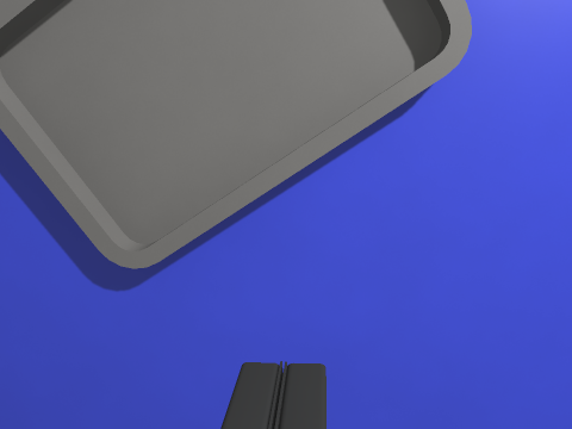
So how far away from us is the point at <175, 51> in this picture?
160 millimetres

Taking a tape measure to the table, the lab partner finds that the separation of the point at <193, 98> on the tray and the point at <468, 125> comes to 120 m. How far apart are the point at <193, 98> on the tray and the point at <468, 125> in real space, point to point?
120 m can't be right. It looks like about 120 millimetres.

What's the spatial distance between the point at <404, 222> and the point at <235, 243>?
80 millimetres

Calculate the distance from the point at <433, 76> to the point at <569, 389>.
174 millimetres

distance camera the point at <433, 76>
144 millimetres

